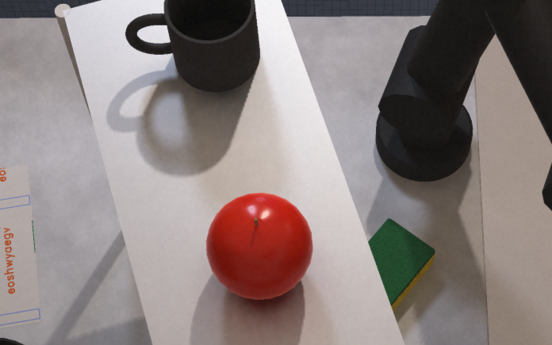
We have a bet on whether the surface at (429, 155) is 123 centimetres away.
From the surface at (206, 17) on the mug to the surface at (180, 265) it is 23.6 centimetres.
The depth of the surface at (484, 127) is 270.5 centimetres.
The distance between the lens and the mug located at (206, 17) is 119.5 centimetres.
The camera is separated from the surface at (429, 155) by 159.2 centimetres.
